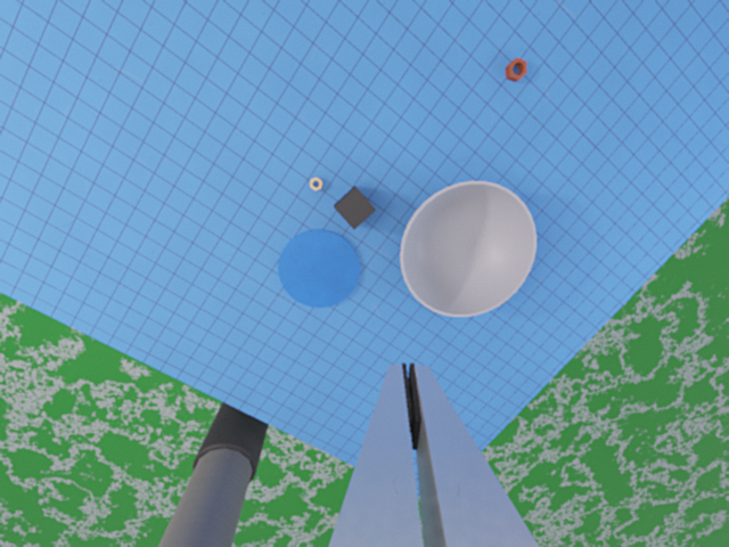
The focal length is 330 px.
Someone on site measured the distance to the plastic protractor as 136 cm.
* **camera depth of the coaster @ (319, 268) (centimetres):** 41
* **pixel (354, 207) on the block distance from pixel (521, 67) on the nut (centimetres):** 24
